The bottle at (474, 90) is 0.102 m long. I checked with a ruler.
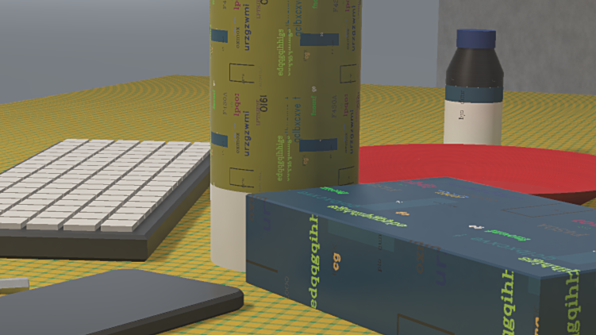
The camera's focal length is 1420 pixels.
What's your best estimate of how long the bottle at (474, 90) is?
0.102 m
